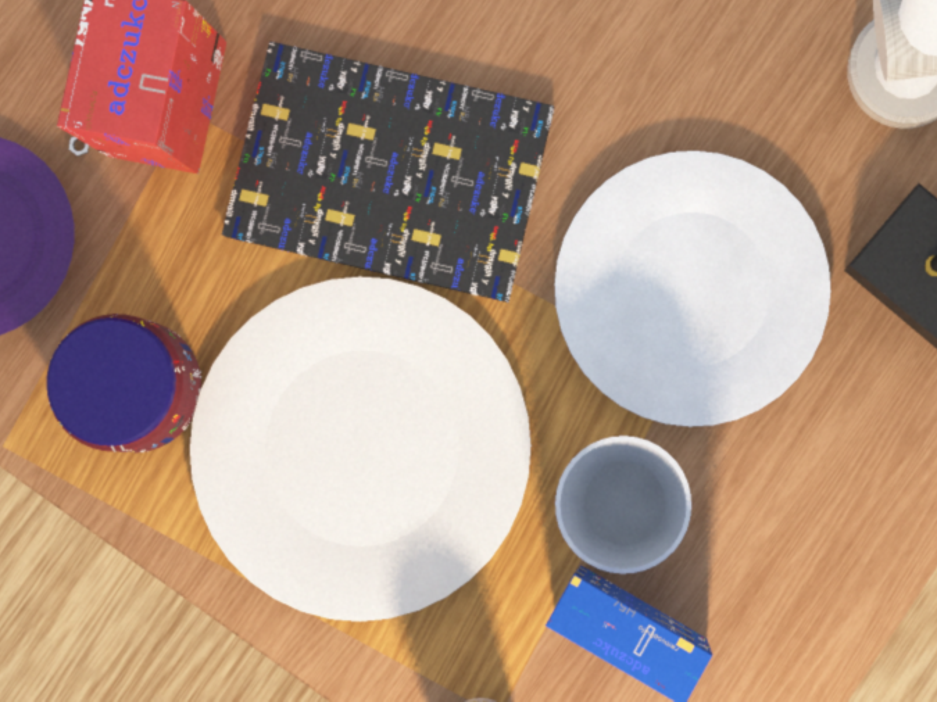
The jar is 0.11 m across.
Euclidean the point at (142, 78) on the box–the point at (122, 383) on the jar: 0.22 m
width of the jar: 0.11 m
